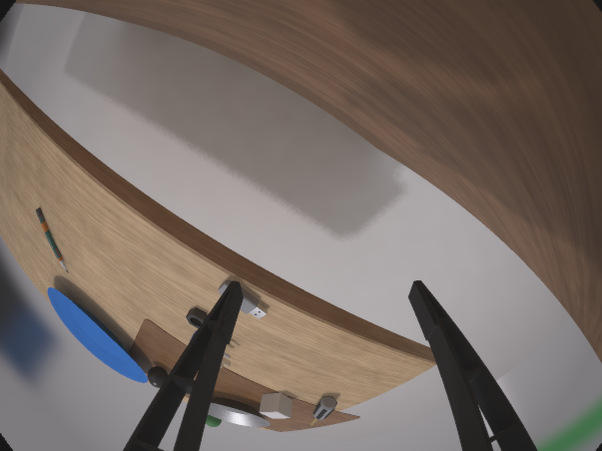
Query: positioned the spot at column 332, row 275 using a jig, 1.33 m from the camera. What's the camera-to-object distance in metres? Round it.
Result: 1.33 m
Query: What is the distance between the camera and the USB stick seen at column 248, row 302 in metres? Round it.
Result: 0.17 m
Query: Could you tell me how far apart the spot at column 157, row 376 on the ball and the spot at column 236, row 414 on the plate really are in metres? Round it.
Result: 0.2 m
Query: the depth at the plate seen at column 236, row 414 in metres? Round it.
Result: 0.35 m
